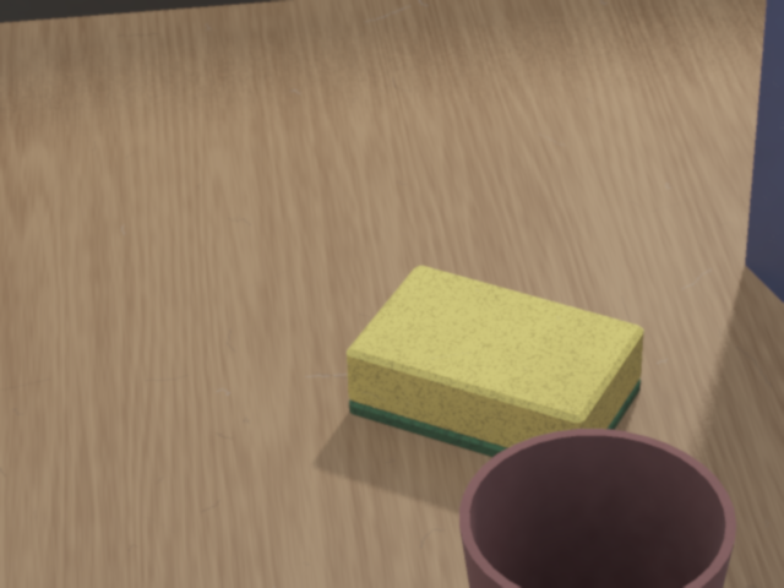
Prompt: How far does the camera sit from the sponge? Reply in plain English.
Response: Maybe 870 millimeters.

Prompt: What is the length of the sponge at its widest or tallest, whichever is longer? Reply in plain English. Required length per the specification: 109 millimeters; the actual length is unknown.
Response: Somewhere around 102 millimeters.

